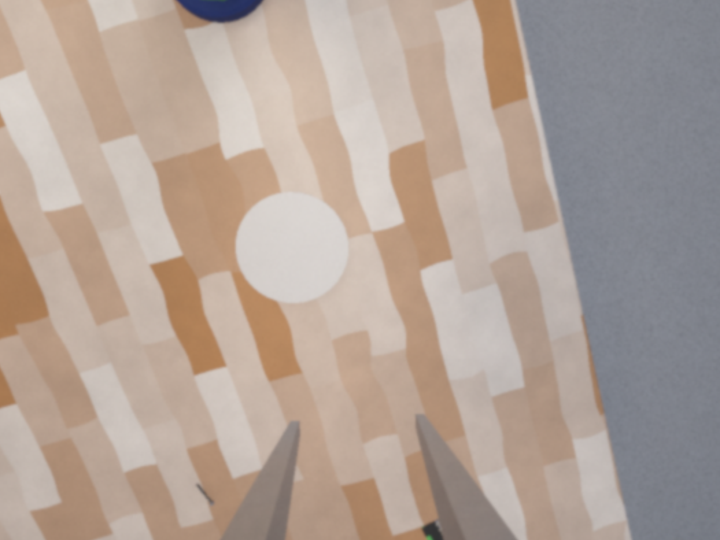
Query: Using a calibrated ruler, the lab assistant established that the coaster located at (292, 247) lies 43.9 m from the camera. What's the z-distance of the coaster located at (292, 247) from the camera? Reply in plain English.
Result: Roughly 43.9 centimeters. The 43.9 m figure must have the wrong number or unit.
